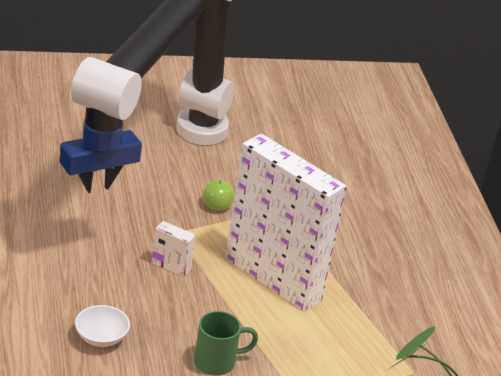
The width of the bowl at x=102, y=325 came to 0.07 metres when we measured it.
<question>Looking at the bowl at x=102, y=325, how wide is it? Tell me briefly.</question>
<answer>Edge to edge, the bowl at x=102, y=325 spans 0.07 metres.</answer>
